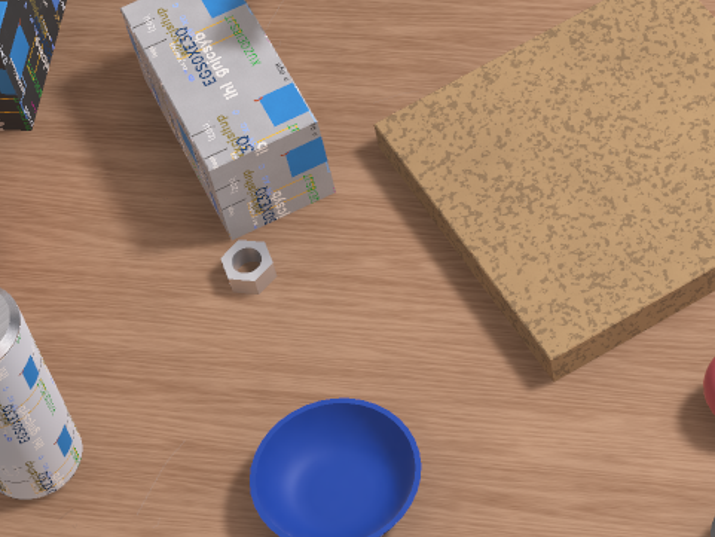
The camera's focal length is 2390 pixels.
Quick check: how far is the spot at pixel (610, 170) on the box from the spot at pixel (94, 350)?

0.3 metres

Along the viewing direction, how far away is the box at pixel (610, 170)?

1.28 metres

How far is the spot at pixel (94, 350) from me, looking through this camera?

1.3 metres

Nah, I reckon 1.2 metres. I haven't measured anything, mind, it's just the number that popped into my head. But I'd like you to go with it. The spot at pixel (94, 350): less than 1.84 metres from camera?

yep

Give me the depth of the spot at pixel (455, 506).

1.21 metres

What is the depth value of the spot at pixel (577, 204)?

1.27 metres

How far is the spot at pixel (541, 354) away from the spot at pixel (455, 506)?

0.09 metres

